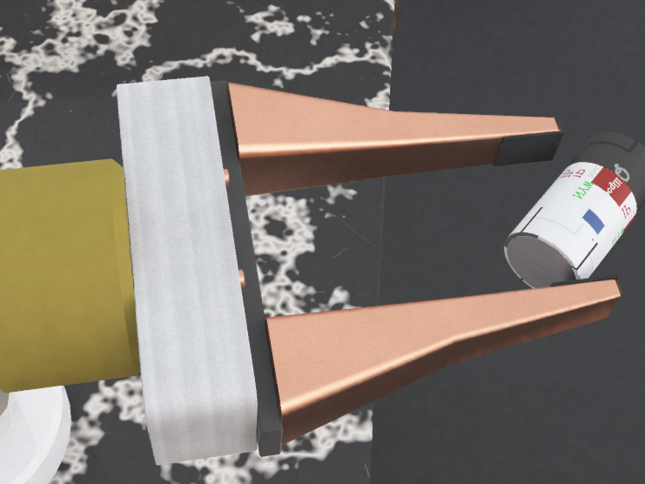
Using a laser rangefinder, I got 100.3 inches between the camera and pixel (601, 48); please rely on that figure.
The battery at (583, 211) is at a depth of 13.8 inches.
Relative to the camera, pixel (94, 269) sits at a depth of 12.1 inches.
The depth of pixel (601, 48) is 100.3 inches.
